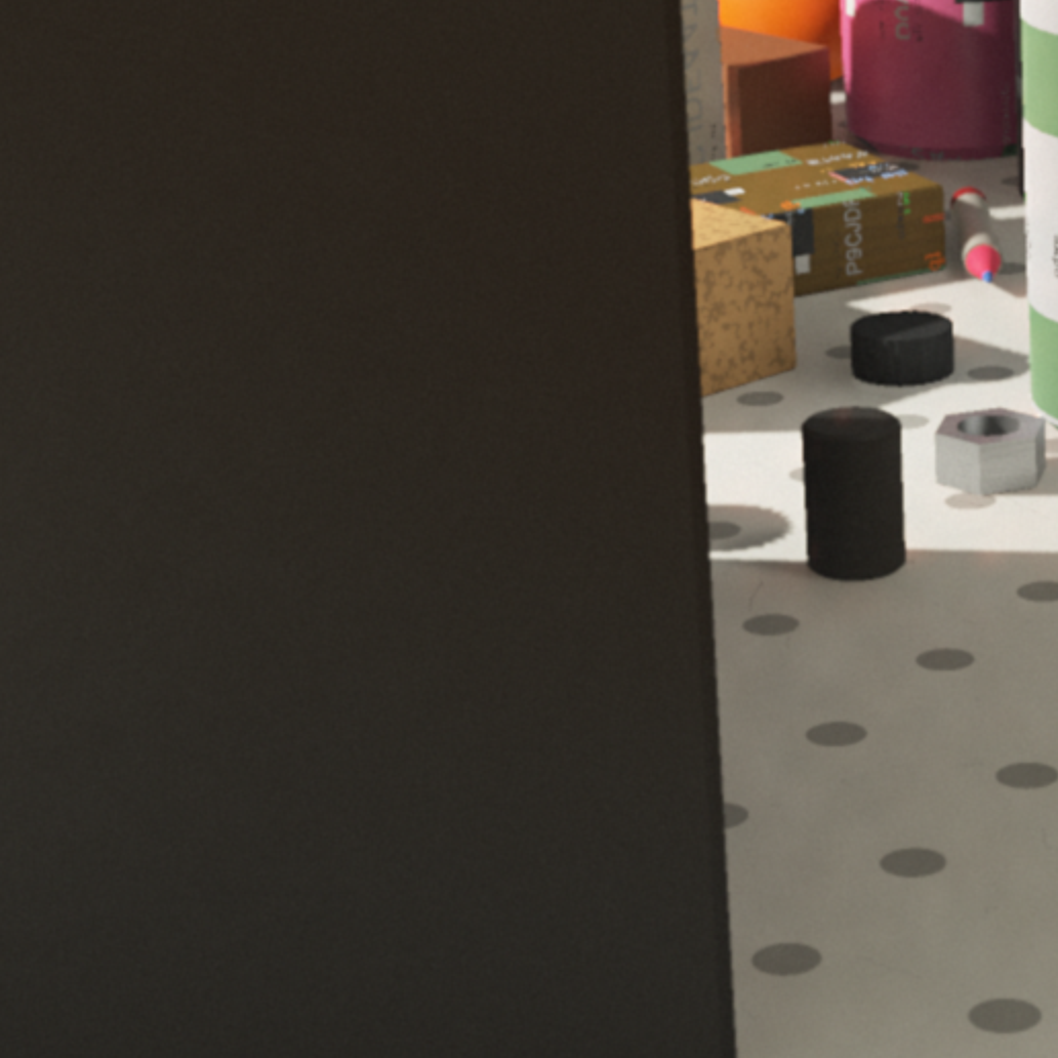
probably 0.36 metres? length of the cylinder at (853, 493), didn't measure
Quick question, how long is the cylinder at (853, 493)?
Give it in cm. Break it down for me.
Depth ≈ 83.8 cm
Edges: (850, 406), (857, 580)
Apparent size = √((857 − 850)² + (580 − 406)²) = 174 px
Focal length ≈ 3580 px
Real size = depth × apparent size ÷ focal length = 83.8 × 174 ÷ 3580 = 4.1 cm
